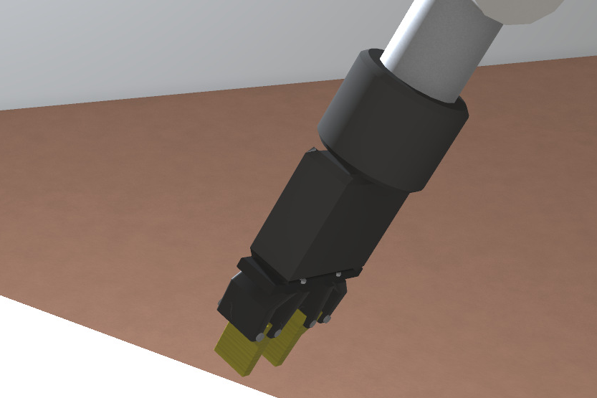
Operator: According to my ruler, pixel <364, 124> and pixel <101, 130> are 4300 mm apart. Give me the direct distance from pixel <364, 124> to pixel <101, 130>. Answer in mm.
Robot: 4300
